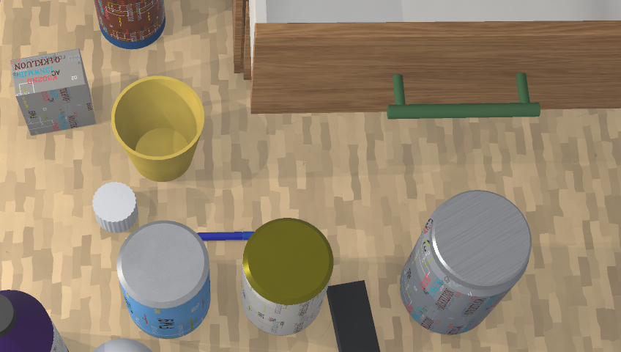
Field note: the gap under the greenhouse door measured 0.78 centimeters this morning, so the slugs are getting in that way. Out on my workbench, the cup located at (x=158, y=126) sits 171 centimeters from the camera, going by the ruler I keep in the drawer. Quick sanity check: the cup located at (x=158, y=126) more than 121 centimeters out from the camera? yes
